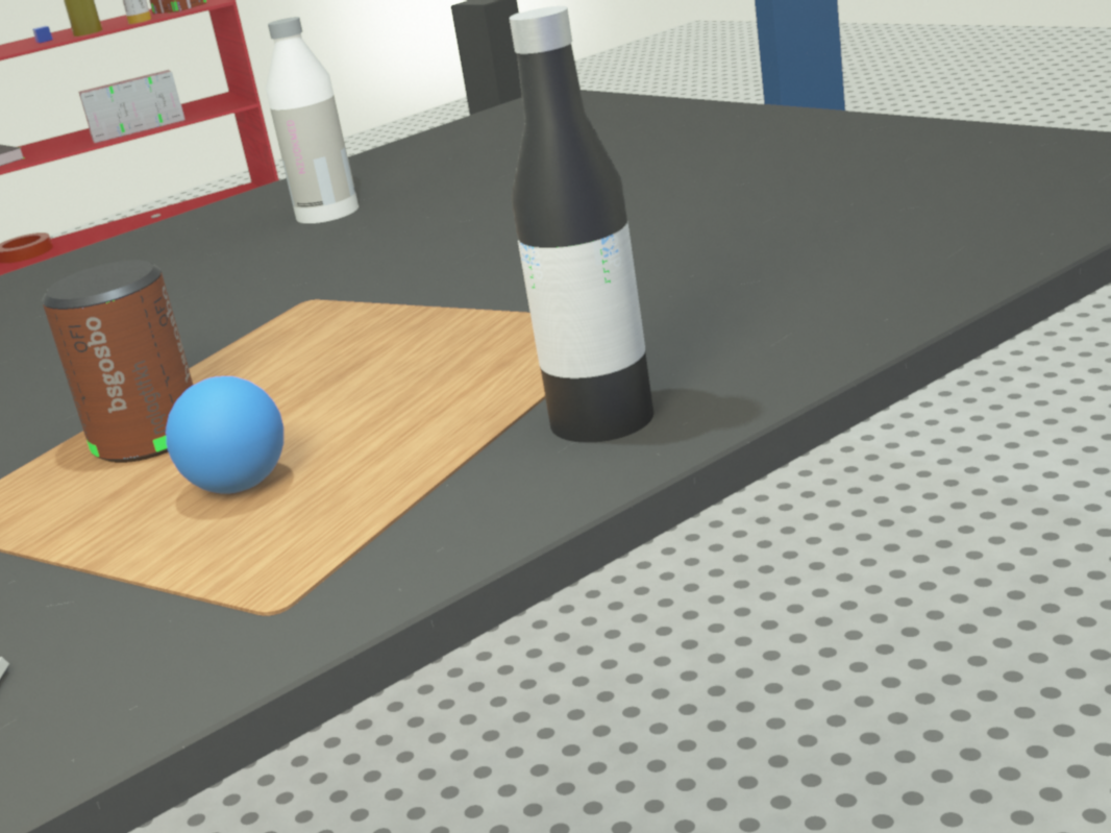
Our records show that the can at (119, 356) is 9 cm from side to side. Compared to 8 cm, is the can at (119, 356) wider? Yes
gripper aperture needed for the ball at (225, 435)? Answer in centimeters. 8 cm wide.
